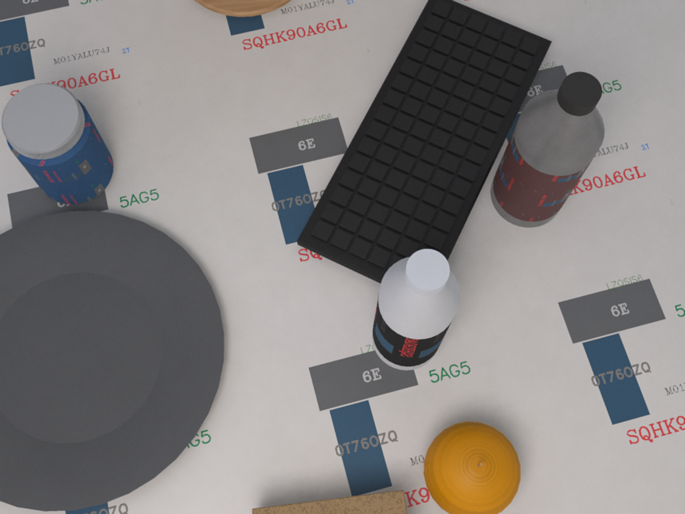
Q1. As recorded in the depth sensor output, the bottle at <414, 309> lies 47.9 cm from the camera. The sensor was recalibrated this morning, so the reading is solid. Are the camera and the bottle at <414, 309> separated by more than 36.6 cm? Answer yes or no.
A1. yes

